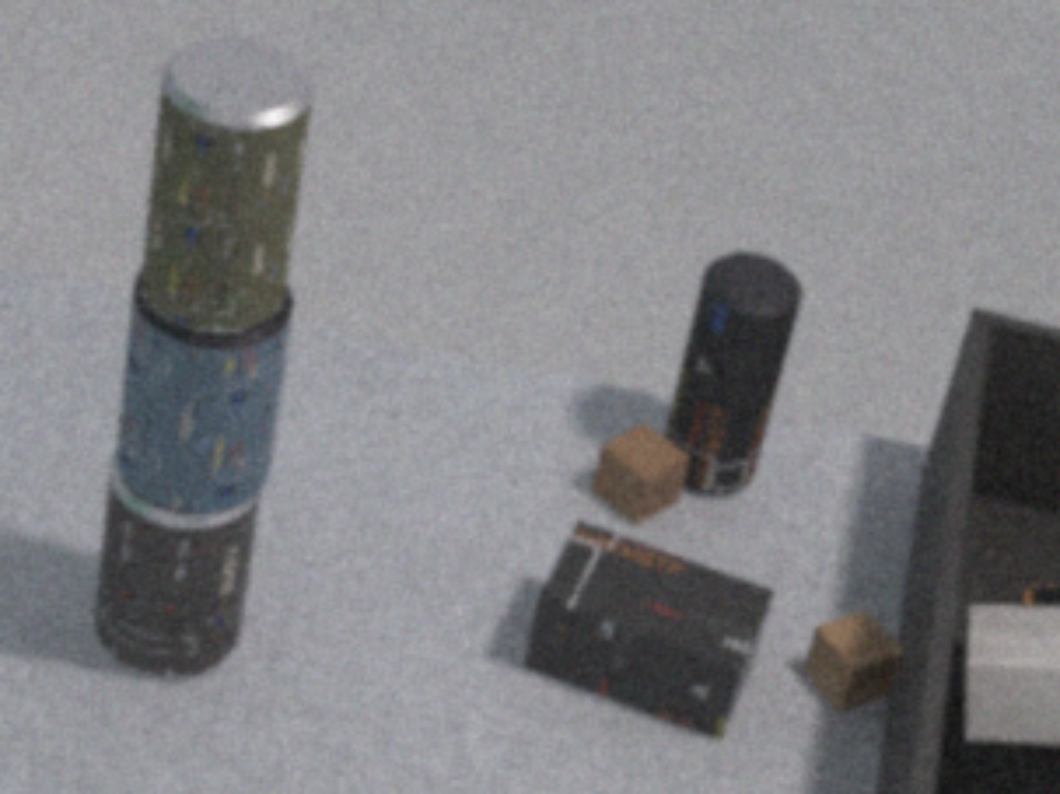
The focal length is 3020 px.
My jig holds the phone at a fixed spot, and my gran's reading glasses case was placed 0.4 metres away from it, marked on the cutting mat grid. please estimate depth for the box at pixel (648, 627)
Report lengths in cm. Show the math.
Physical size ~ 10.8 cm
Edge pixels: (542, 590), (749, 666)
Apparent size = sqrt((749 - 542)**2 + (666 - 590)**2) = 221 px
Distance from the camera = focal length * physical size / apparent size = 3020 * 10.8 / 221 = 147.6 cm
